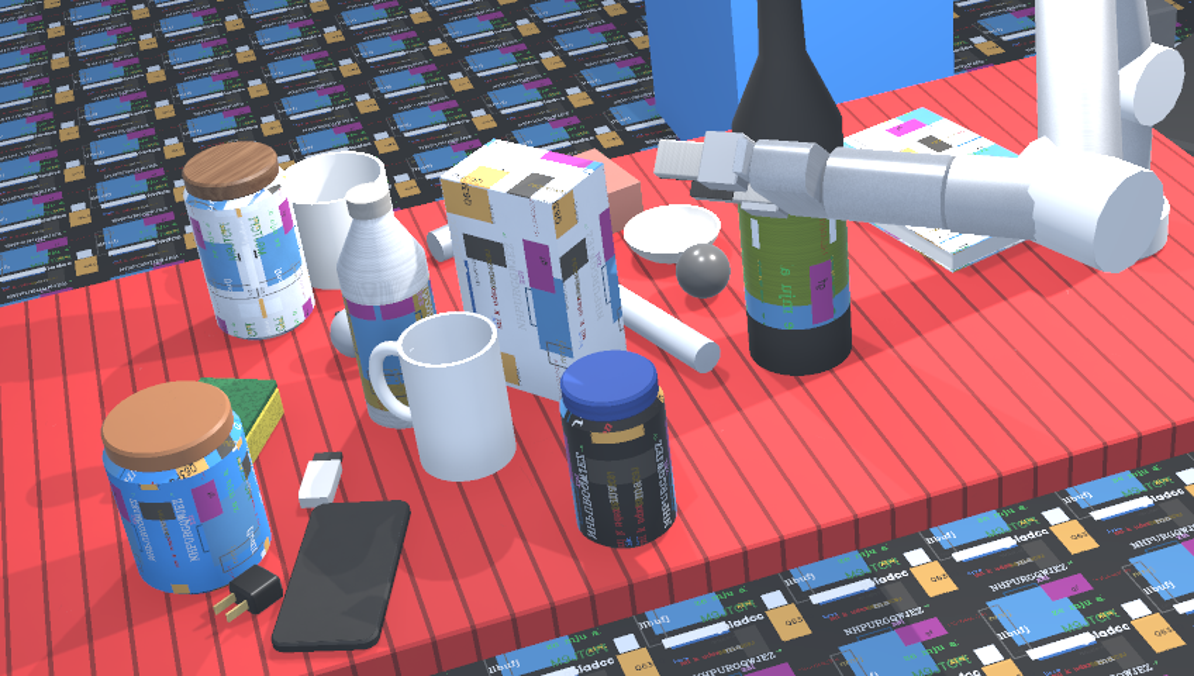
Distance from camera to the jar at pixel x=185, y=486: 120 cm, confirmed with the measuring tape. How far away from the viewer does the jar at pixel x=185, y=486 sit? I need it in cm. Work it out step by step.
Distance from the camera = 120.0 cm (your figure)
So the depth is 120.0 cm.
